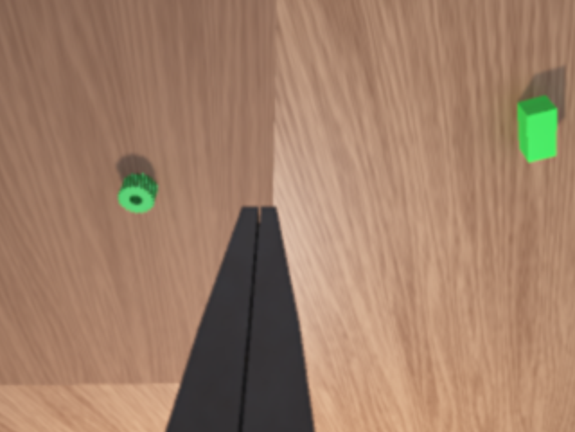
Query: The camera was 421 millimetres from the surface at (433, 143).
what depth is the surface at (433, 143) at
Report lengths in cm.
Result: 42.1 cm.
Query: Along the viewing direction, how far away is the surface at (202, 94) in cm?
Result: 38.5 cm.
